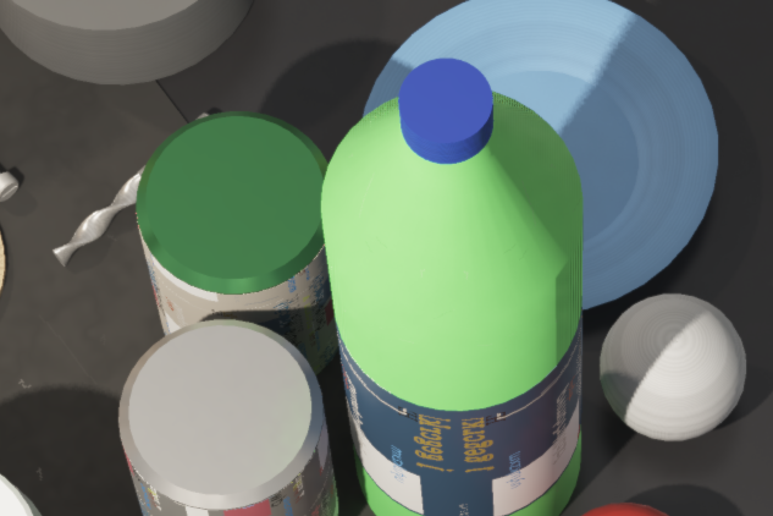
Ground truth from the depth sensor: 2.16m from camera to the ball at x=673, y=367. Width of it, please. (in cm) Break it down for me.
Distance from the camera = 216.0 cm (from the question)
Edge pixels: (600, 367), (745, 367)
Size in pixels = 745 − 600 = 145 px
Focal length ≈ 4030 px
True size = distance from the camera × size in pixels ÷ focal length = 216.0 × 145 ÷ 4030 = 7.8 cm
